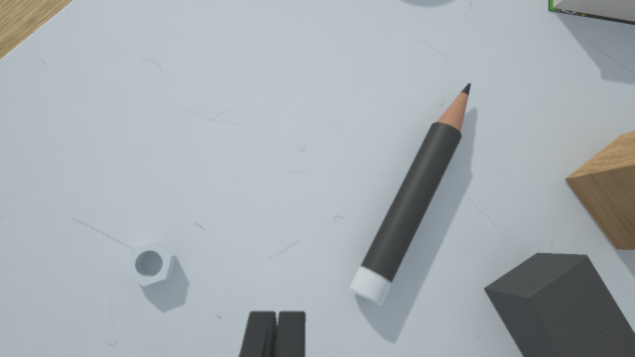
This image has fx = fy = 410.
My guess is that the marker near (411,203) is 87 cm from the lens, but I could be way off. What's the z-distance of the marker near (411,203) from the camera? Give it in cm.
17.9 cm.
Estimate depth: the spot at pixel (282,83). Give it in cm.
19.6 cm.
